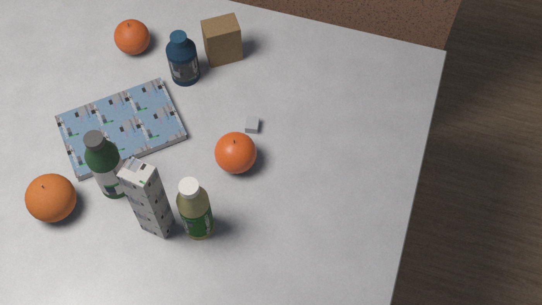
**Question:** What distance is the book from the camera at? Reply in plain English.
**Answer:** About 44.2 in.

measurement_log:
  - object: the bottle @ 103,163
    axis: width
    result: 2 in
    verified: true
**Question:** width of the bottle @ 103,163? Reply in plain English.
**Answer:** The stated value is 2 in.

